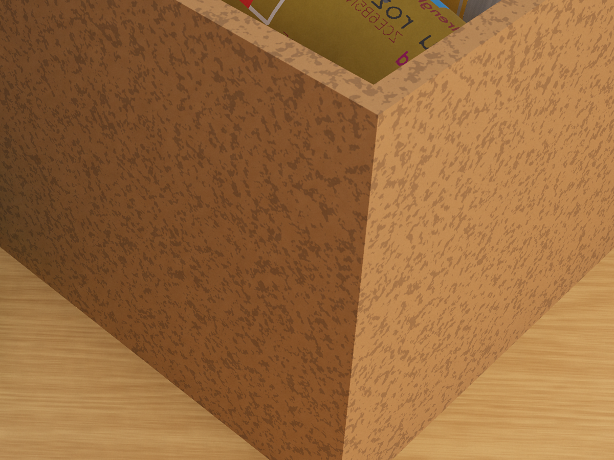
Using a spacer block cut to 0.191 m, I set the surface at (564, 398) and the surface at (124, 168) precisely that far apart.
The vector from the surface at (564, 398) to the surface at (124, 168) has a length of 0.191 m.
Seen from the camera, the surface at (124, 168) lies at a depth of 0.389 m.
